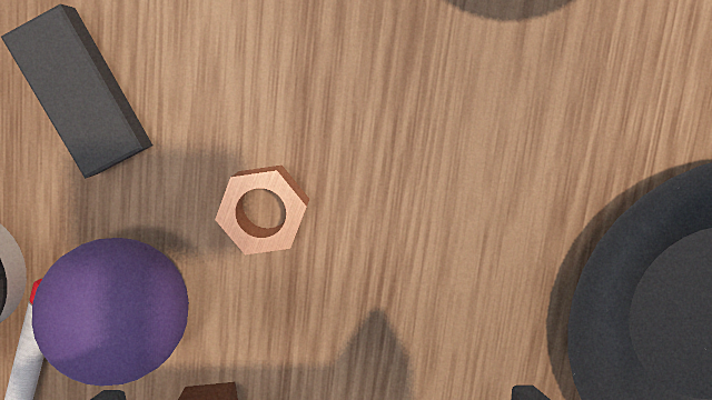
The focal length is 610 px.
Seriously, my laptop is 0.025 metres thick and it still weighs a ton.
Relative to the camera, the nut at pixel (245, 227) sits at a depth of 0.25 metres.
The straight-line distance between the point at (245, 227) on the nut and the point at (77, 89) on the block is 0.084 metres.
